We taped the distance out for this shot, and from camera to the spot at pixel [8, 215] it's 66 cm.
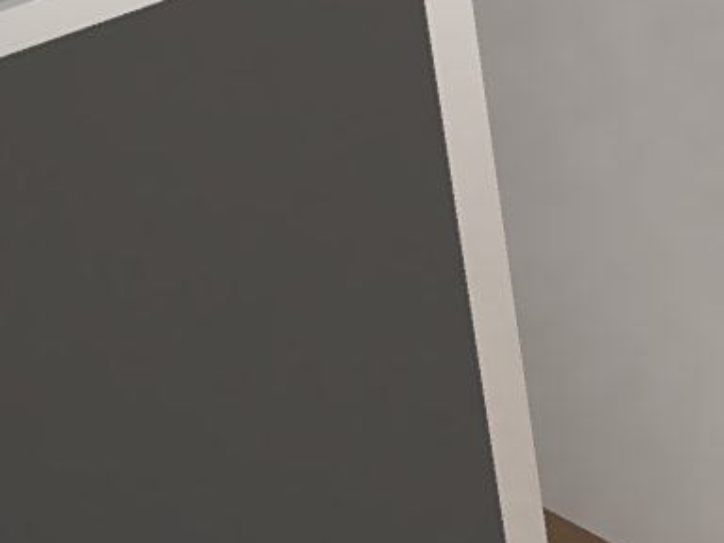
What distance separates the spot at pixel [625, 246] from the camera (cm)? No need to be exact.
76 cm.
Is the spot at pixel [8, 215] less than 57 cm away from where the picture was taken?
No.
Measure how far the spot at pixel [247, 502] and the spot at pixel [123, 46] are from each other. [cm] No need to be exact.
13 cm.
